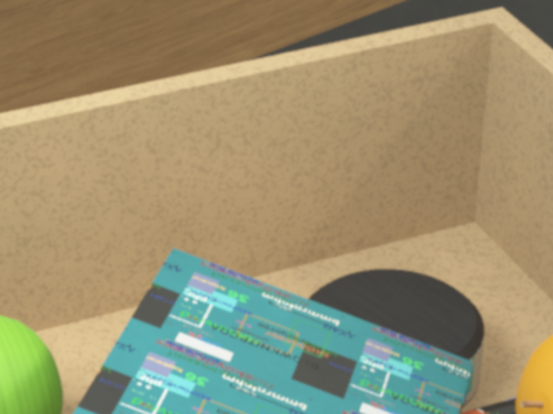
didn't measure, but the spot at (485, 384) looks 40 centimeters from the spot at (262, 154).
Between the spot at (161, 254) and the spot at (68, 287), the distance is 5 centimeters.
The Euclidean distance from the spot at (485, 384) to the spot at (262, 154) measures 15 centimeters.
